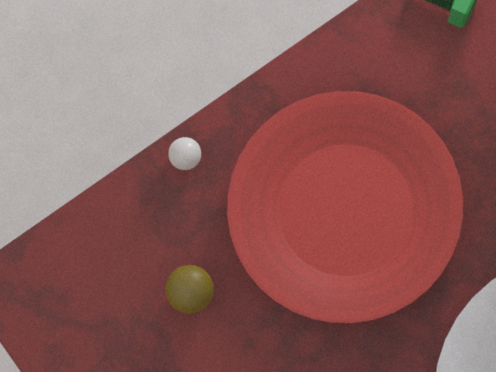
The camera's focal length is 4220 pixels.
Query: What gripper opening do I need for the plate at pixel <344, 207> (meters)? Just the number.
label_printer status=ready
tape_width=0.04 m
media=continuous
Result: 0.19
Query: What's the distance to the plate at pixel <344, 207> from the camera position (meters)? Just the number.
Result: 3.51
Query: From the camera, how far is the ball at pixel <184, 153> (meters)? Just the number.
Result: 3.5
